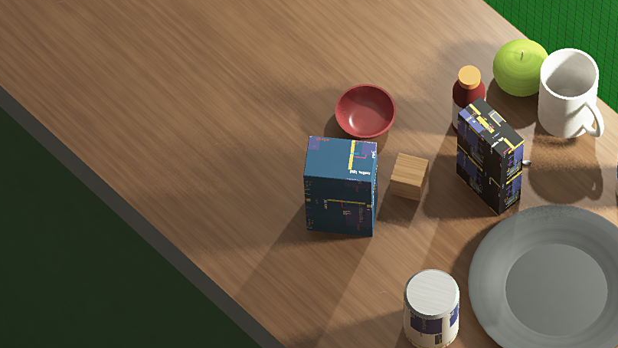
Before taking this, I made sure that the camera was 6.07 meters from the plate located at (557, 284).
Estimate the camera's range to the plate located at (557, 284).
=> 6.07 meters
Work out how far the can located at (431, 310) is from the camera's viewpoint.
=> 5.9 meters
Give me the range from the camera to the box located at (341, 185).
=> 5.96 meters
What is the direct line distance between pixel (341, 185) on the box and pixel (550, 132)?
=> 0.48 meters
